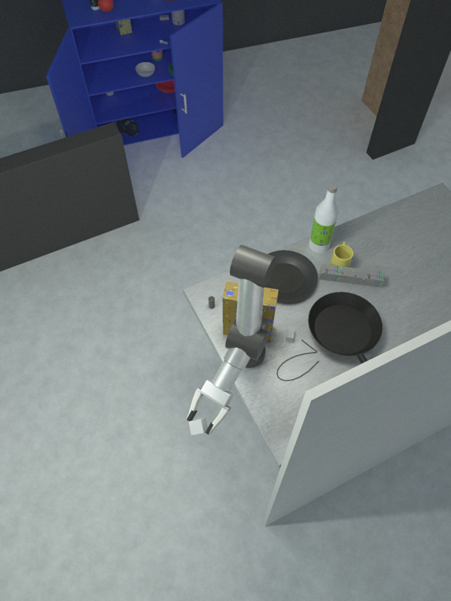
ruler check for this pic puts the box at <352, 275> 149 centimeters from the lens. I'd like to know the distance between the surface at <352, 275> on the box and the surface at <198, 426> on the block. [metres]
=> approx. 0.66 meters
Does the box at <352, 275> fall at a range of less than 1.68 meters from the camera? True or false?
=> true
